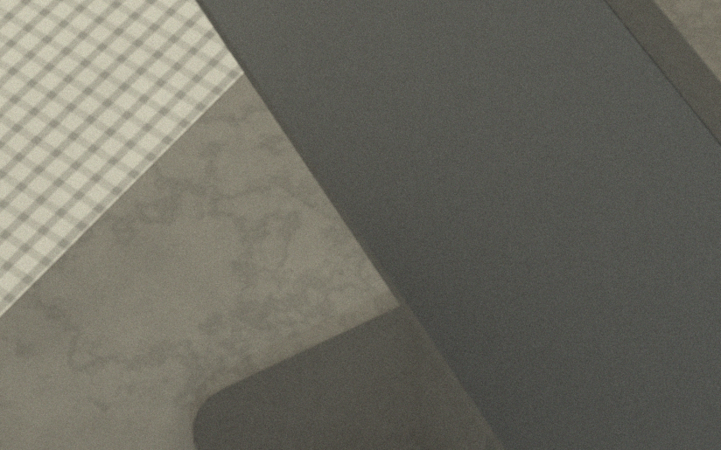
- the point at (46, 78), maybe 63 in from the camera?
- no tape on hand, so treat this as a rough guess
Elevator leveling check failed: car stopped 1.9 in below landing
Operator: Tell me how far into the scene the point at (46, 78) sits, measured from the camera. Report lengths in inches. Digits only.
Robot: 82
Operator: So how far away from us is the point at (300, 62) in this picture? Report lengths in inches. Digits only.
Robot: 39.3
